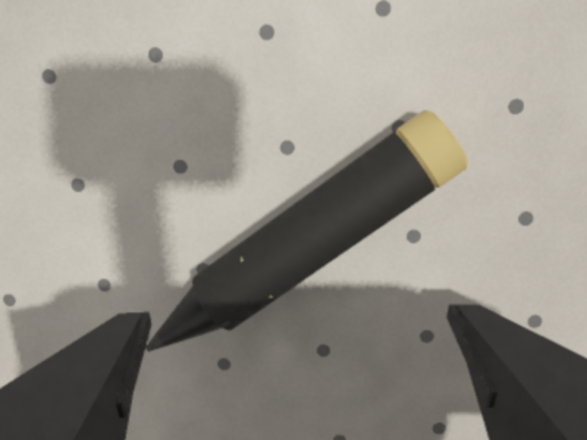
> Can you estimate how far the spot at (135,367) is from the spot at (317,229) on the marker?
Close to 51 millimetres.
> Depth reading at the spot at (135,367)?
Its depth is about 115 millimetres.
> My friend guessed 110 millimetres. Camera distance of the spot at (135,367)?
Depth: 115 millimetres.
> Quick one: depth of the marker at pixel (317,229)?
About 127 millimetres from the camera.
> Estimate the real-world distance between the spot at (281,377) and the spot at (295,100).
approx 78 millimetres
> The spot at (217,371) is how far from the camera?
Estimated at 155 millimetres.
